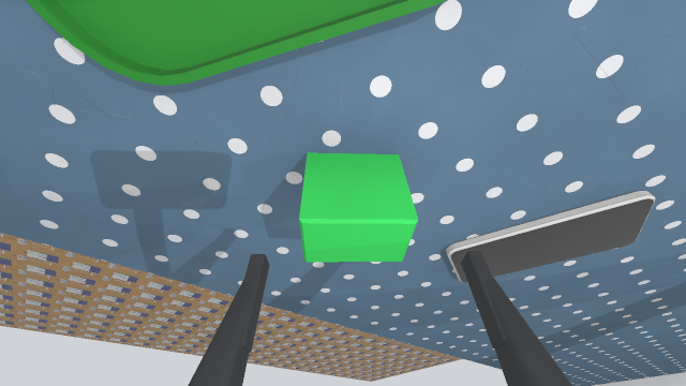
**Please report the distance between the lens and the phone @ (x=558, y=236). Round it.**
21 cm.

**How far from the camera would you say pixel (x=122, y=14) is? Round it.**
10 cm.

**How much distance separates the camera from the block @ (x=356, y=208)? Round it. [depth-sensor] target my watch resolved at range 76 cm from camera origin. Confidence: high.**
13 cm.

